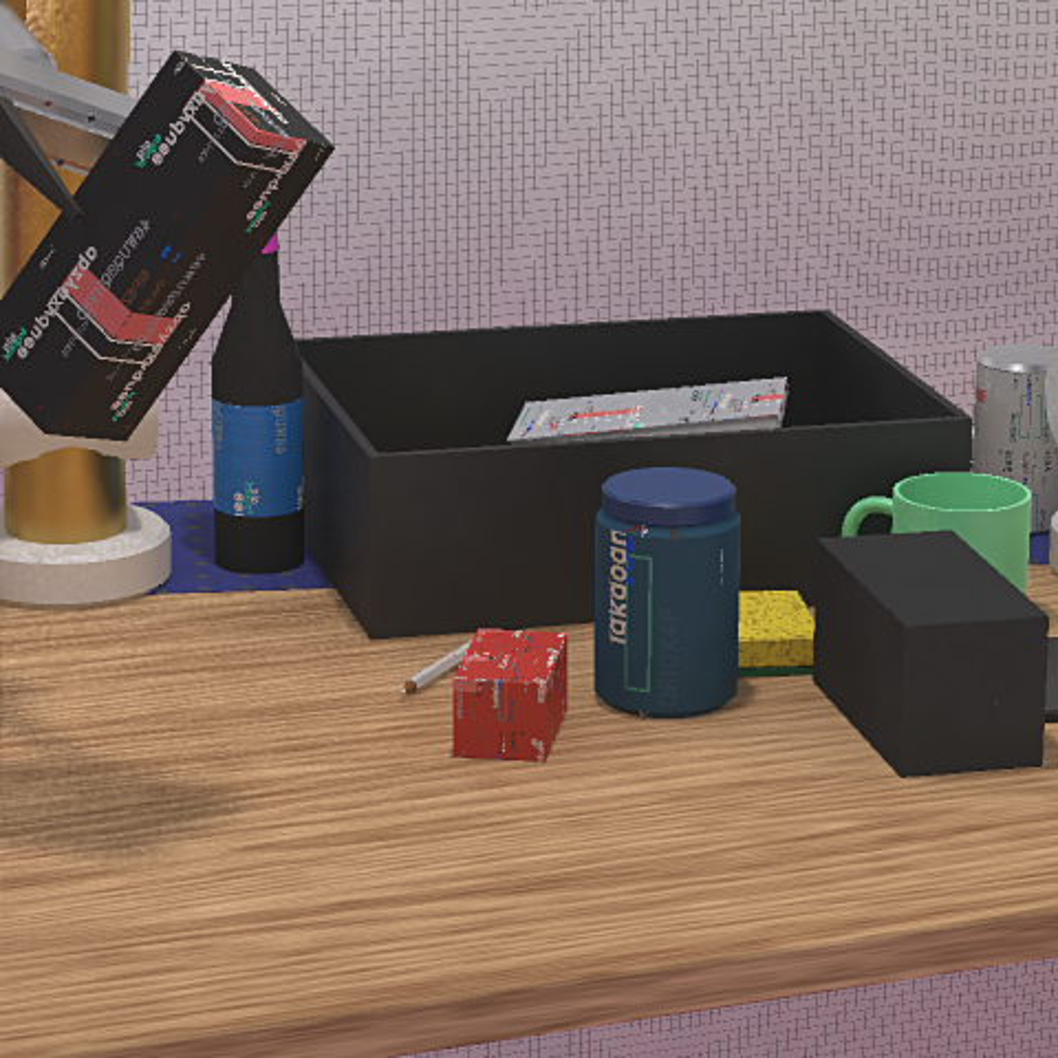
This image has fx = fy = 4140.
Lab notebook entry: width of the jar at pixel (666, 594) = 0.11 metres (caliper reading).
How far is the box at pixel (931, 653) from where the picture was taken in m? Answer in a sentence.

The depth is 3.05 metres.

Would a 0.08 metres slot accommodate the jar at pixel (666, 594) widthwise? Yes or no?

no

